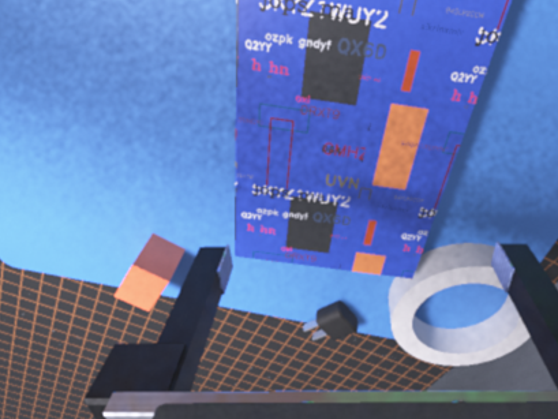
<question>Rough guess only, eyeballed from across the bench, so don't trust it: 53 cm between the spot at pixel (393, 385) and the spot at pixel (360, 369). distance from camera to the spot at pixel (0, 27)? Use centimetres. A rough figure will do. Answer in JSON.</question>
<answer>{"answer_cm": 23}</answer>
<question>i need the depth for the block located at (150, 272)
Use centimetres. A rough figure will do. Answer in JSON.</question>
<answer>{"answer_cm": 27}</answer>
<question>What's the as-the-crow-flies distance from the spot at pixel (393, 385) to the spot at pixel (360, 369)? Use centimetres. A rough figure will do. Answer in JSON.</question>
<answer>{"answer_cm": 4}</answer>
